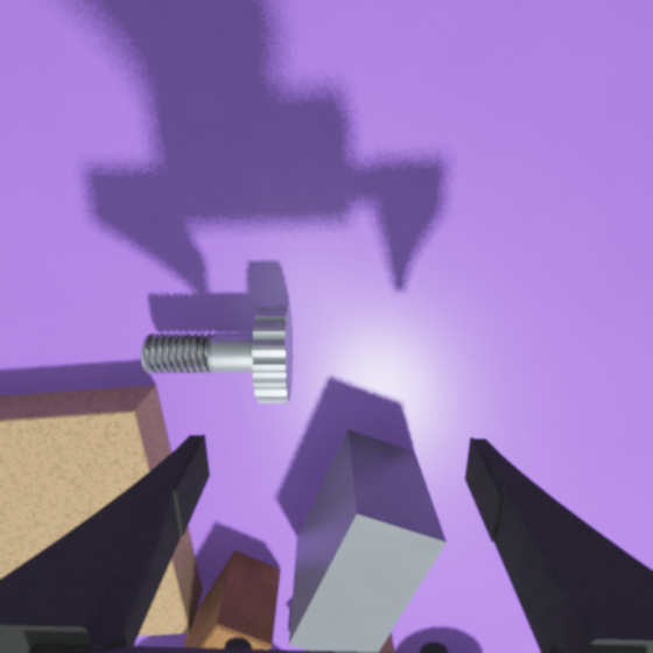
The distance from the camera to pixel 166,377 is 22.9cm.
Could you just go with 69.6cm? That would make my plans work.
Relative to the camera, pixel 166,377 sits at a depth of 22.9cm.
